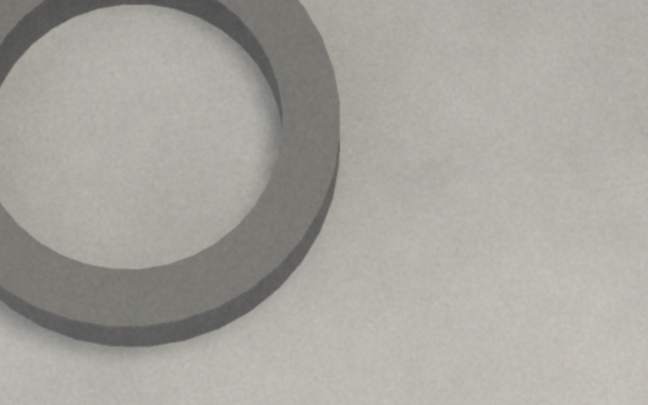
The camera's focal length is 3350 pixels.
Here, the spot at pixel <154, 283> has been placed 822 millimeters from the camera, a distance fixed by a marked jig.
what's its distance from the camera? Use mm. From what you told me, 822 millimetres.
